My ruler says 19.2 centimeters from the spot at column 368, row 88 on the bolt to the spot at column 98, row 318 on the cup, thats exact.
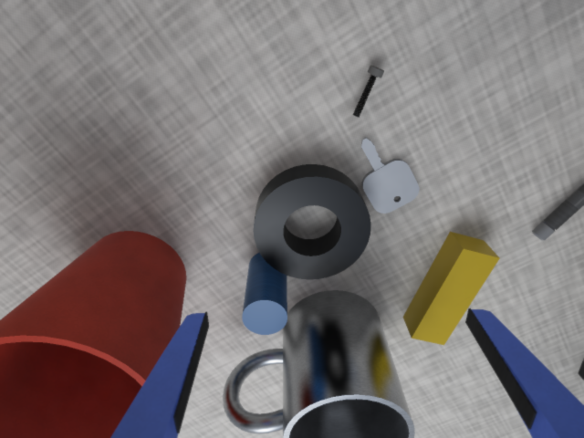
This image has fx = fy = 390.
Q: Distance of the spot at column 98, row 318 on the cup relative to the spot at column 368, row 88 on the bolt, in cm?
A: 19.2 centimeters
